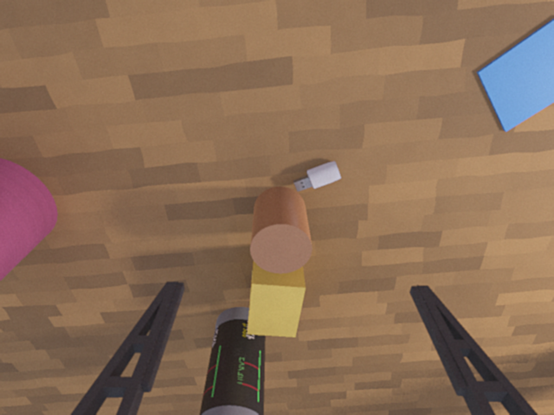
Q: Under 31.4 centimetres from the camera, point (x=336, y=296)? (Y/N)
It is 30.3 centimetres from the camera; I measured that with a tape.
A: Y
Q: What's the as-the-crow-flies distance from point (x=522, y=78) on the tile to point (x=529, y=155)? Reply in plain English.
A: A string stretched from point (x=522, y=78) on the tile to point (x=529, y=155) would measure 5.8 centimetres.
